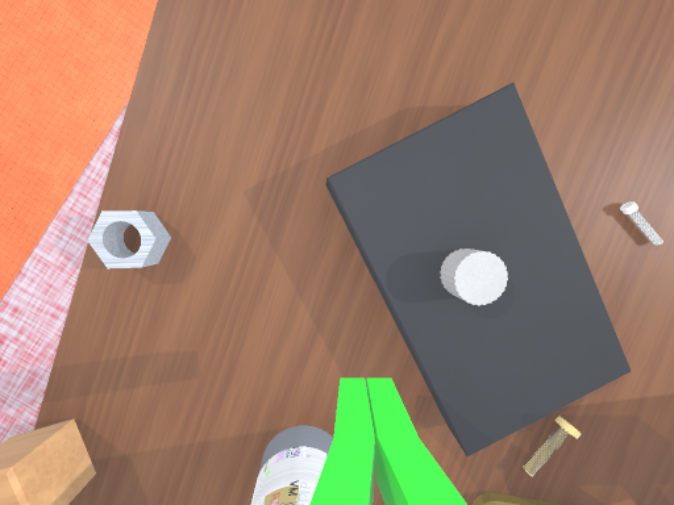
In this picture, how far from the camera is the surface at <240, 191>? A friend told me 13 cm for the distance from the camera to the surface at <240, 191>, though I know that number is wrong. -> 14.1 cm
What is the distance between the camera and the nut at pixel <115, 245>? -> 13.4 cm
